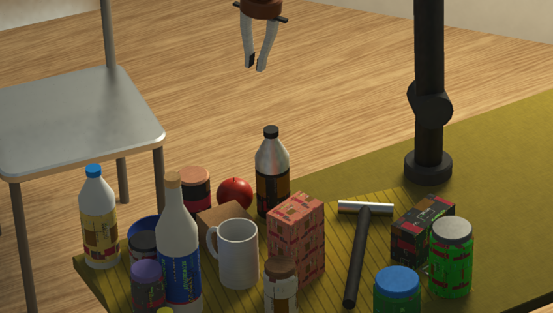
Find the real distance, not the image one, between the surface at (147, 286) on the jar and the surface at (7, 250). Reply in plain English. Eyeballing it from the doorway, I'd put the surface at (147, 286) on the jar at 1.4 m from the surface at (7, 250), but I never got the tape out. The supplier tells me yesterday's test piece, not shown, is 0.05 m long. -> 1.76 m or so.
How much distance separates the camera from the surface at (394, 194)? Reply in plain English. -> Looks like 3.4 m.
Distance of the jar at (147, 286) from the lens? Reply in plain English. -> About 3.01 m.
